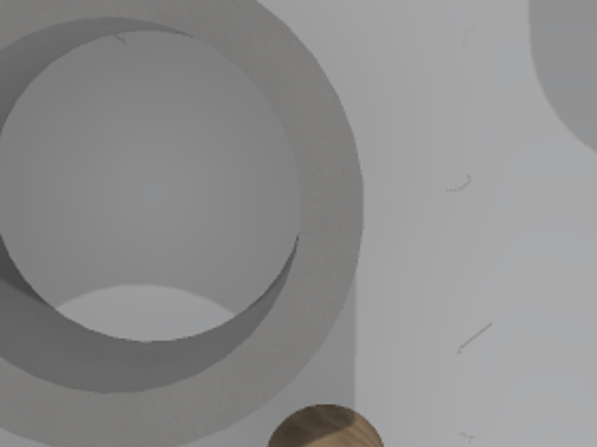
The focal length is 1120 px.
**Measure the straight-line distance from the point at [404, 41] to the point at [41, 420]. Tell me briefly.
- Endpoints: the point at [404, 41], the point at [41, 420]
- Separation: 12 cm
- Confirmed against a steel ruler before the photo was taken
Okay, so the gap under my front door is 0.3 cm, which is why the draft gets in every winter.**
Straight line: 12 cm.

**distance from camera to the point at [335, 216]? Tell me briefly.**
Depth: 22.4 cm.

